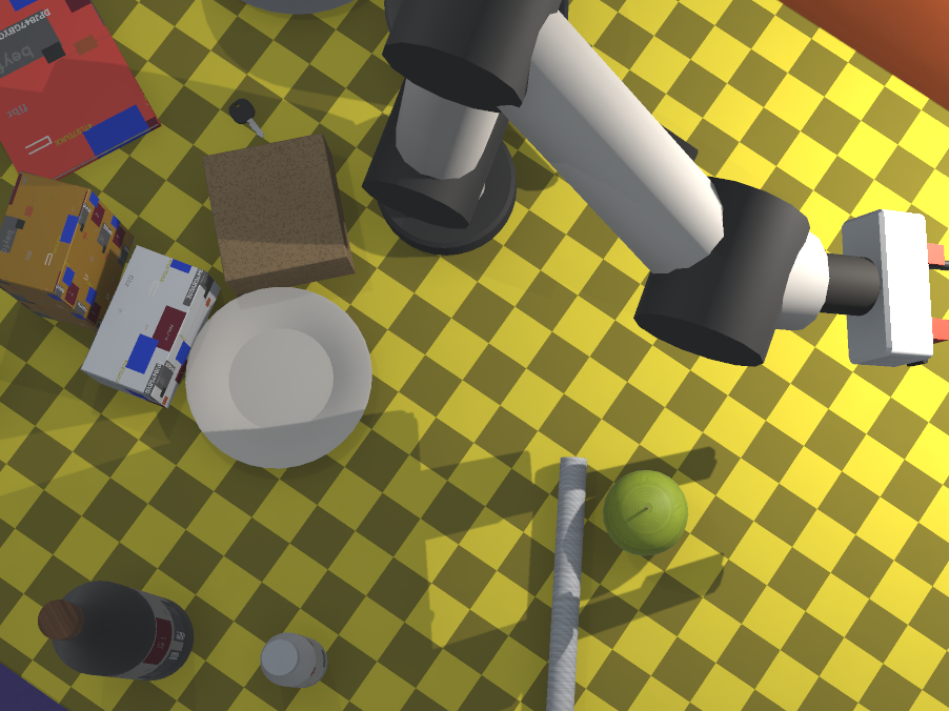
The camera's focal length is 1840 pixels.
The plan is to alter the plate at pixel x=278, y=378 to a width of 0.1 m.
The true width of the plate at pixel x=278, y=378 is 0.17 m.
